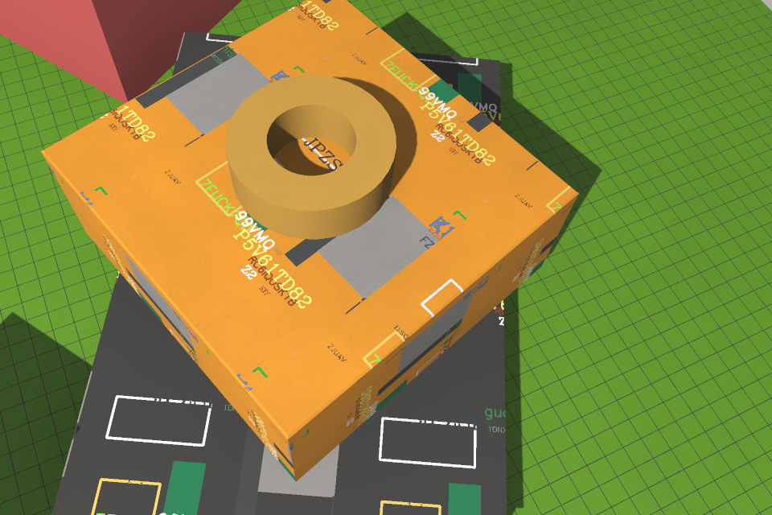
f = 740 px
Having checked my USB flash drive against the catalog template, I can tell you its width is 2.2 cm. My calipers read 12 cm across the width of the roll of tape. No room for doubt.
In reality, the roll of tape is 12 cm wide.
